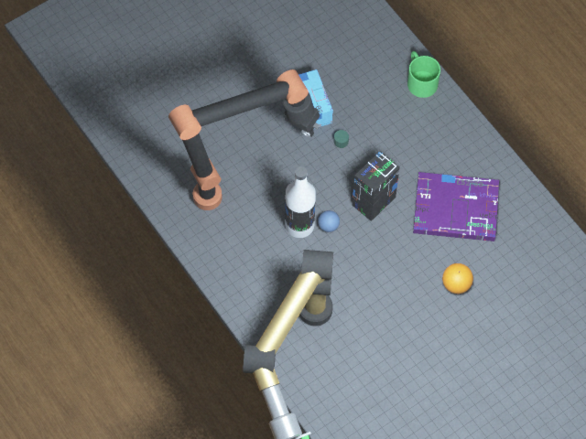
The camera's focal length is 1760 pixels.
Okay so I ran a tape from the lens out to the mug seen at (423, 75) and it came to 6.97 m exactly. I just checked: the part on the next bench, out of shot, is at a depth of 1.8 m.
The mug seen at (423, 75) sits 6.97 m from the camera.
